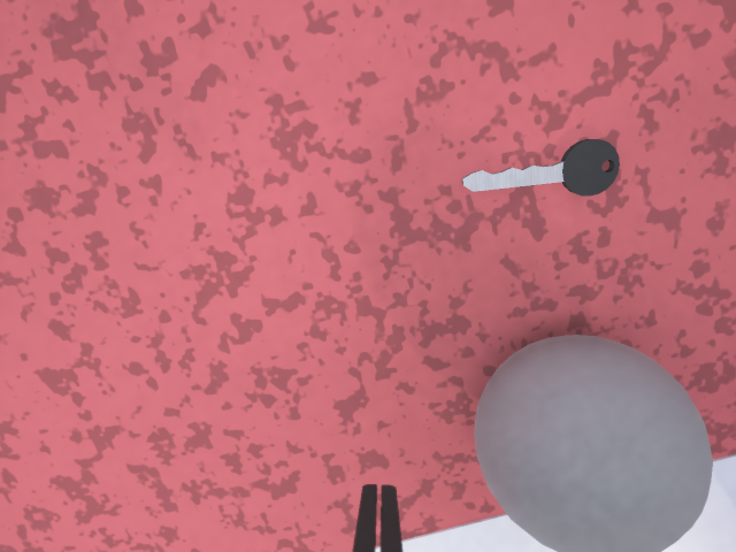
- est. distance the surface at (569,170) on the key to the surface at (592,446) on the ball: 8.5 cm.
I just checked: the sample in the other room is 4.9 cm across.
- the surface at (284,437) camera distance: 18.7 cm.
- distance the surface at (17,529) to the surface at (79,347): 10 cm.
